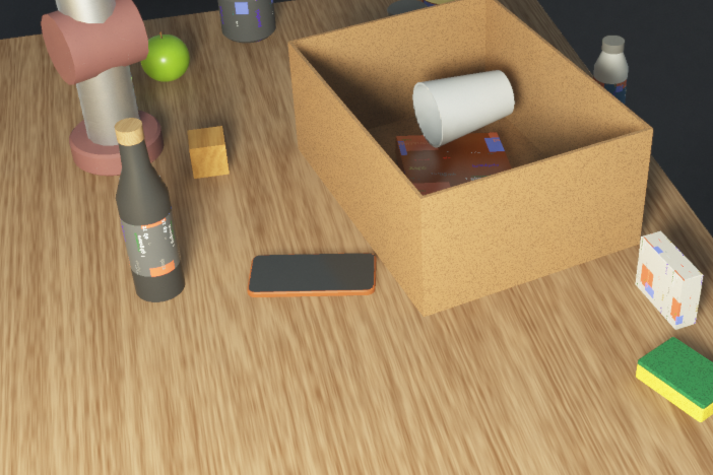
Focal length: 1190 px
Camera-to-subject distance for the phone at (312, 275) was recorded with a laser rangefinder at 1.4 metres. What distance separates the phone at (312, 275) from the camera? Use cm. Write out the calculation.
Distance ≈ 140.0 cm (from the question)
There's nothing to calculate: the depth is 140.0 cm.
